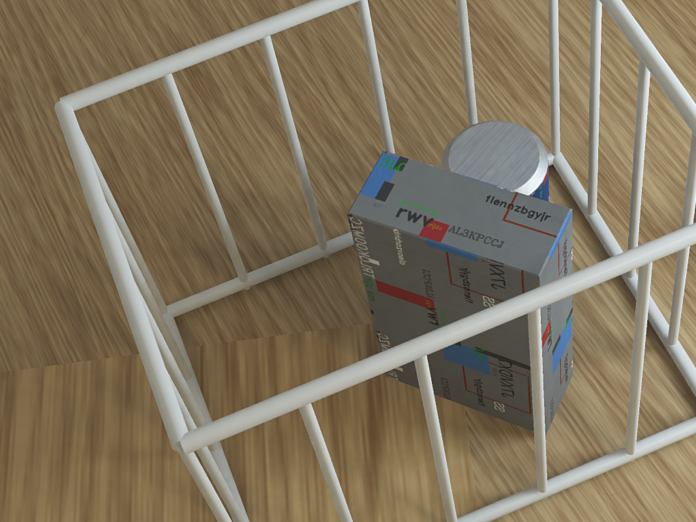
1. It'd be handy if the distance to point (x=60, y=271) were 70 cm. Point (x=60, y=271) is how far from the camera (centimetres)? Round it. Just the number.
84
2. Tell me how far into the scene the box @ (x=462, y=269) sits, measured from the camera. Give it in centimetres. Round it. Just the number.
63
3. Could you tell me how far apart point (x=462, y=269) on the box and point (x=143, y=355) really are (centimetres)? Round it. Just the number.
16
